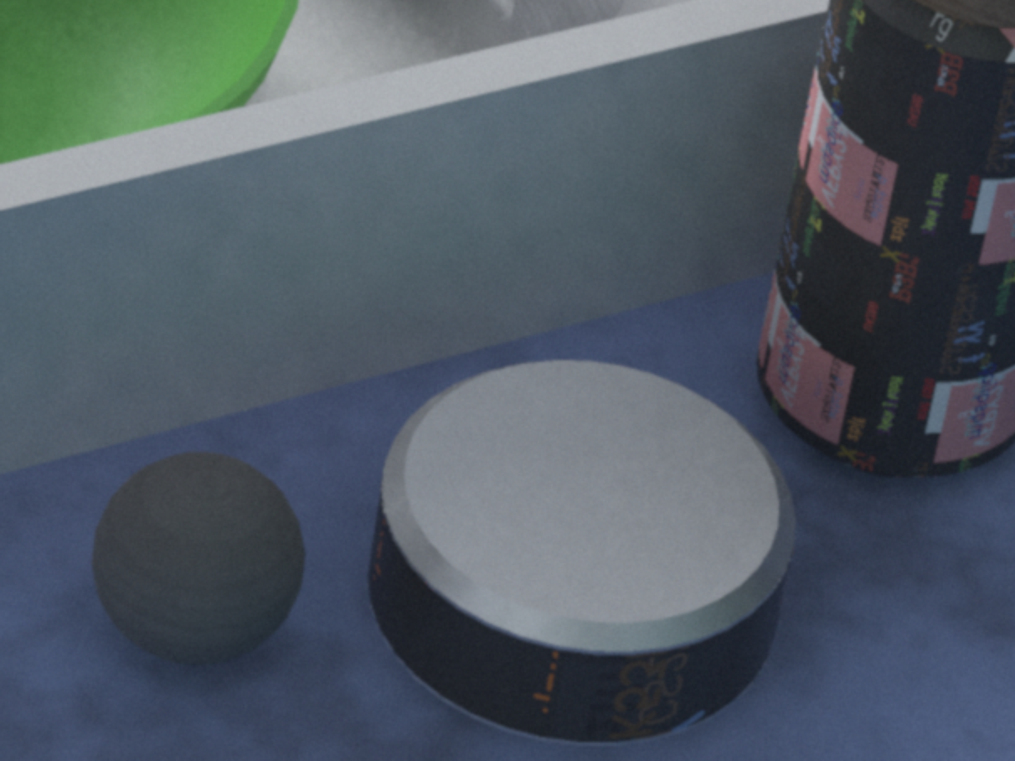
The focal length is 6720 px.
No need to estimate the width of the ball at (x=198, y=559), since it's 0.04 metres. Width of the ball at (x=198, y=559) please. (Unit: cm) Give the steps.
Physical span = 4.0 cm (your figure)
So the width is 4.0 cm.
